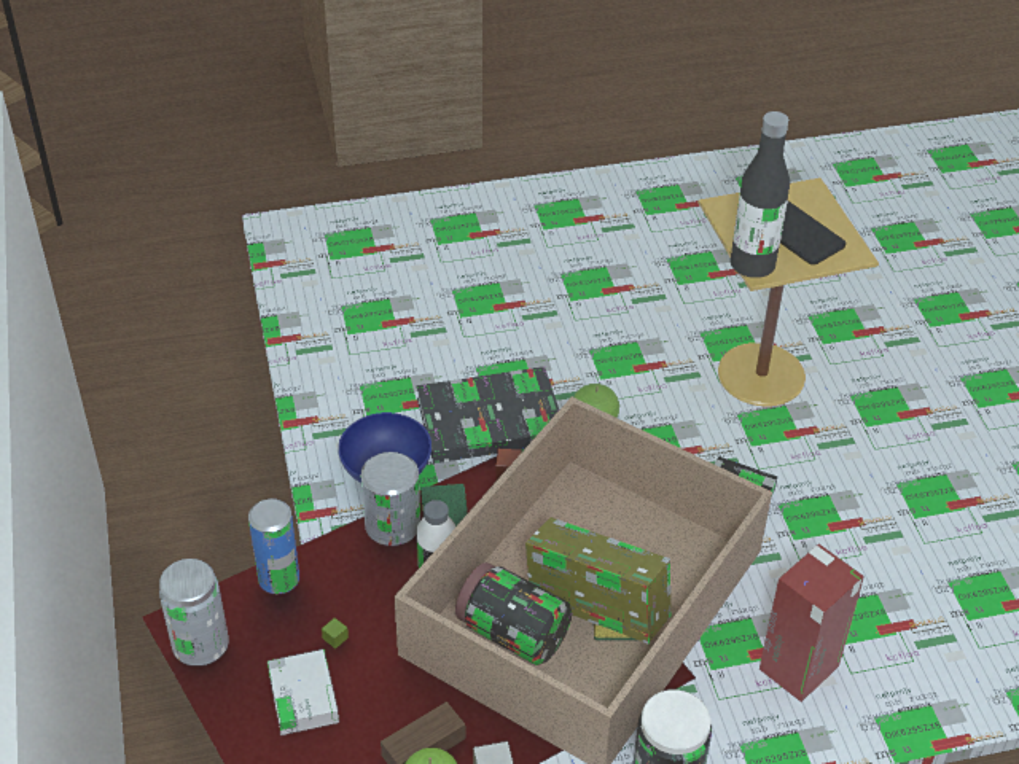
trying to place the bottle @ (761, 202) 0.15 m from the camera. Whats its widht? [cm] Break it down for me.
Depth ≈ 200.4 cm
Edges: (741, 190), (787, 198)
Span in pixels = √((787 − 741)² + (198 − 190)²) = 47 px
Focal length ≈ 1610 px
Actual span = depth × span in pixels / focal length = 200.4 × 47 / 1610 = 5.9 cm
